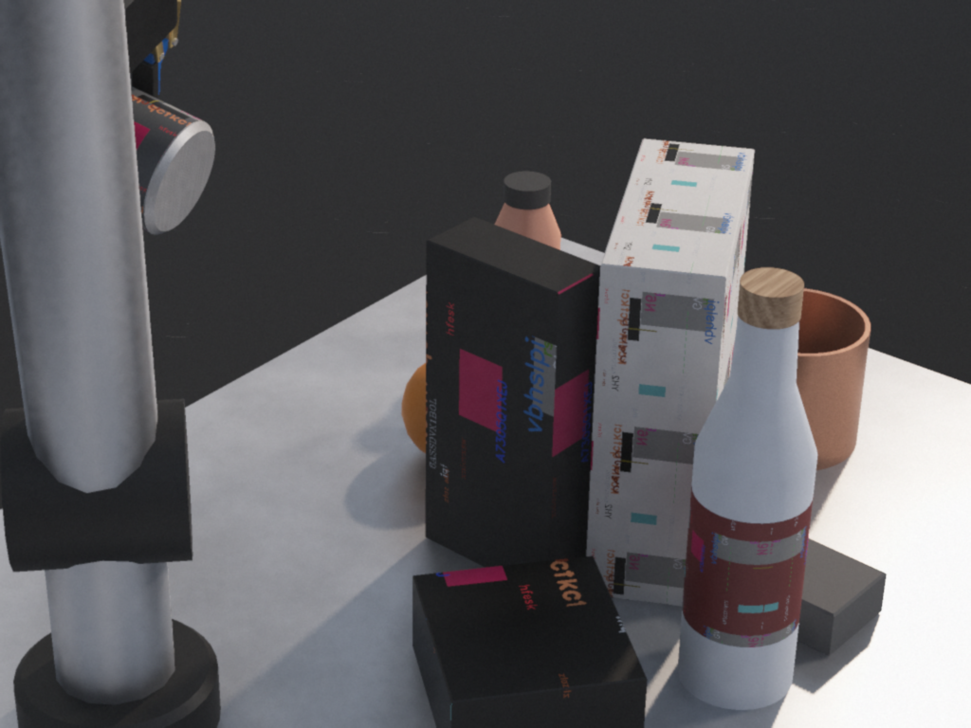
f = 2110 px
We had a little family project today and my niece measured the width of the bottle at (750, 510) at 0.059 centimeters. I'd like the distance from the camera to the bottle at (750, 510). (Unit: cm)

101.7 centimeters or so.

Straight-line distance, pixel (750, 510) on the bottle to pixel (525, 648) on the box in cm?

Approximately 13.1 centimeters.

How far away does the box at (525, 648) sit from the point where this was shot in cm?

Estimated at 104.2 centimeters.

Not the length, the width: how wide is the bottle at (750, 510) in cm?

That 0.059 centimeters doesn't fit this picture. I'd estimate 5.8 centimeters.

